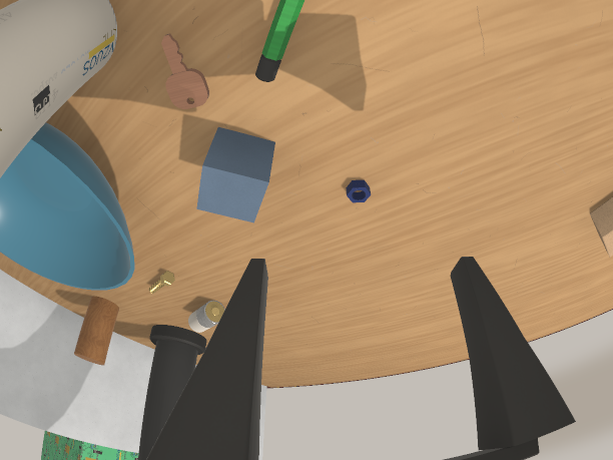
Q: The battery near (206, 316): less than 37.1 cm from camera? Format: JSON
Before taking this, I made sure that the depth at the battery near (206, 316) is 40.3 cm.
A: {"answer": false}
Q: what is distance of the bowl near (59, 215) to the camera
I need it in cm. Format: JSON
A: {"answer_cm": 27}
